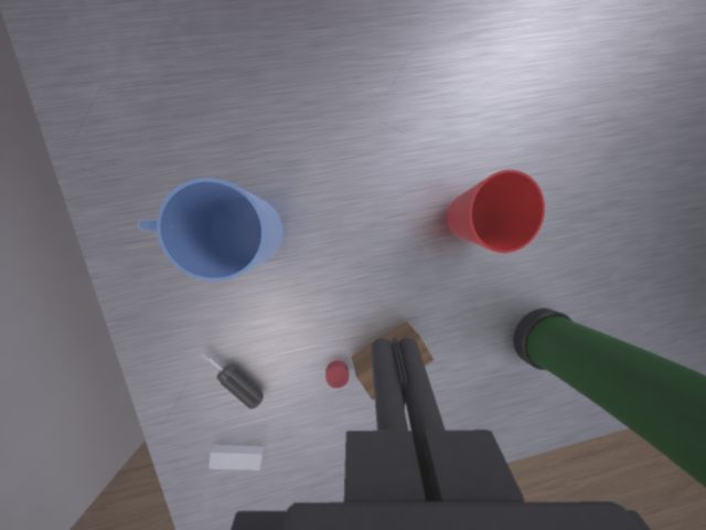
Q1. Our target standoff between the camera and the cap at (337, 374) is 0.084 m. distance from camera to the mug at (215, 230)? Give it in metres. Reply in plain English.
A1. 0.315 m.

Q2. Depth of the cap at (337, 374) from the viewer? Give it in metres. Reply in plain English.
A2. It's 0.346 m away.

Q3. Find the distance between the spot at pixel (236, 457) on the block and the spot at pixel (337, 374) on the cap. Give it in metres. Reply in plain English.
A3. About 0.175 m, straight-line.

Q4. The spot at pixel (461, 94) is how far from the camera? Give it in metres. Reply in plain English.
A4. Maybe 0.334 m.

